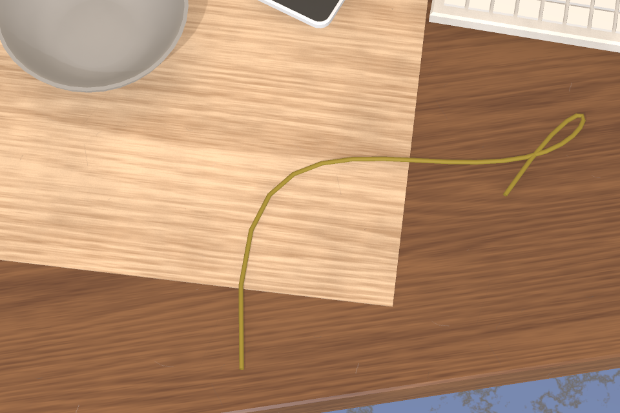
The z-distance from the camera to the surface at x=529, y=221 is 1.34 m.
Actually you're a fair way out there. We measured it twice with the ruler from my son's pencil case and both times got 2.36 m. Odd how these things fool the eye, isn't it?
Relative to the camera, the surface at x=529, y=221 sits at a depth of 2.36 m.
